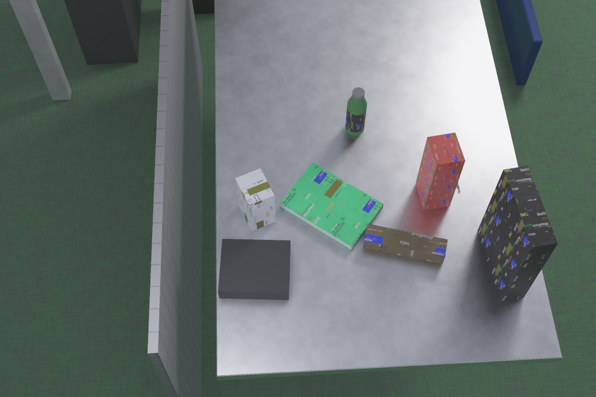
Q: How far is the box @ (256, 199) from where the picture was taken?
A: Its depth is about 1.8 m.
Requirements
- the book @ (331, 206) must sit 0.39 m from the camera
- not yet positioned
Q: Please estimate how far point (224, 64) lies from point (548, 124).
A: 1.26 m or so.
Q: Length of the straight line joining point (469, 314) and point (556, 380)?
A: That's roughly 0.71 m.
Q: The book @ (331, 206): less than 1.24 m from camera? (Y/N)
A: N
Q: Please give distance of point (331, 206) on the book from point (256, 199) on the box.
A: approx 0.21 m
